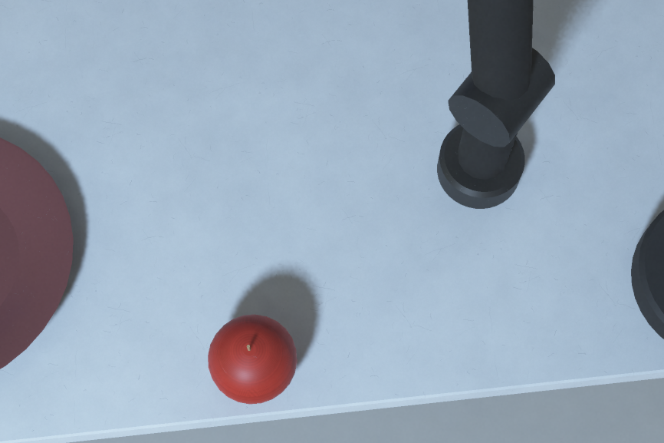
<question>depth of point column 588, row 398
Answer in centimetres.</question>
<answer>Around 175.8 centimetres</answer>
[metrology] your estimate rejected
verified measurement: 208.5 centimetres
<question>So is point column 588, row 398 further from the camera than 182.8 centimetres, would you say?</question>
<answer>Yes</answer>
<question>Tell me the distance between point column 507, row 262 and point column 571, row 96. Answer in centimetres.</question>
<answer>Around 20.8 centimetres</answer>
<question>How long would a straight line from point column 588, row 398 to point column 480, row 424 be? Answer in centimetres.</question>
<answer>Around 21.3 centimetres</answer>
